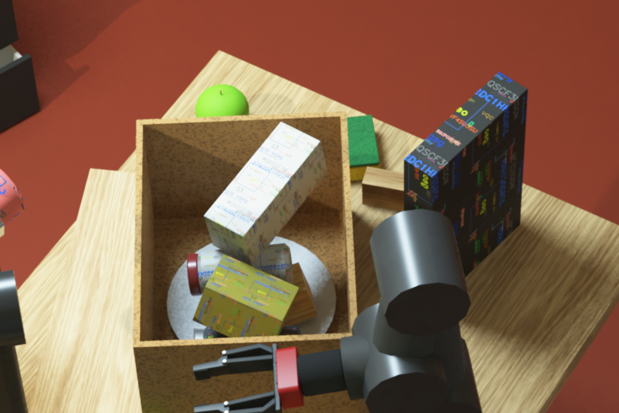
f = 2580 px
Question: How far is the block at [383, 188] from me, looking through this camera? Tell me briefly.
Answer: Maybe 12.5 ft.

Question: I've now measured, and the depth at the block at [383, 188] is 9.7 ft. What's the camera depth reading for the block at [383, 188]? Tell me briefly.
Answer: I'll go with the given 9.7 ft.

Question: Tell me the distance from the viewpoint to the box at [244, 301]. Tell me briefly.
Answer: The camera is 8.9 ft from the box at [244, 301].

